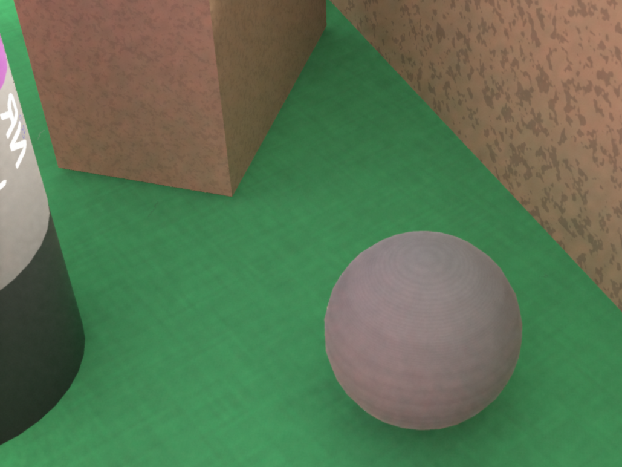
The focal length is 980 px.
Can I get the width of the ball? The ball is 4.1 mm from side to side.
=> Roughly 4.1 cm. The 4.1 mm figure must have the wrong number or unit.
